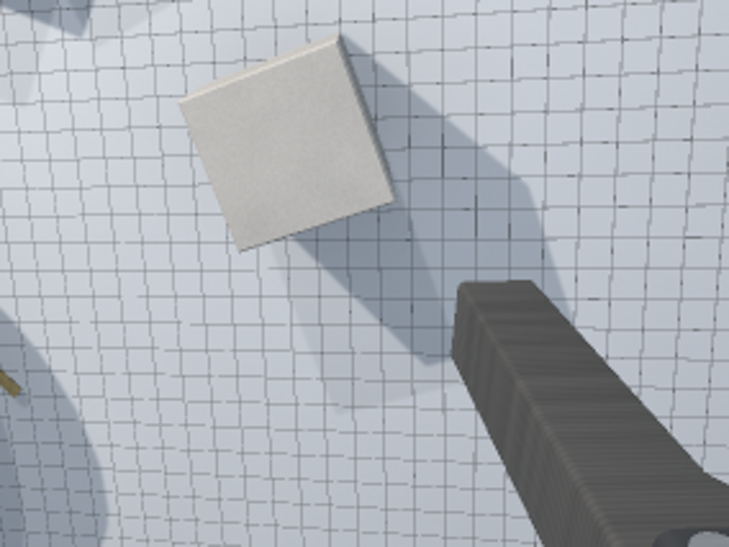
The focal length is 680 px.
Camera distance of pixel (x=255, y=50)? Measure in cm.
Around 17.2 cm.
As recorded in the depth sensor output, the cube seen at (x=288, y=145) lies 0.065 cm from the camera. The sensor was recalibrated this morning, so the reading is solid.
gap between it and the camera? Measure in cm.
0.065 cm can't be right. It looks like about 14.5 cm.
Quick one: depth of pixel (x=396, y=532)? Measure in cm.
About 22.8 cm from the camera.
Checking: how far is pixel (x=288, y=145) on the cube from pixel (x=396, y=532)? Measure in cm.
My estimate is 13.5 cm.
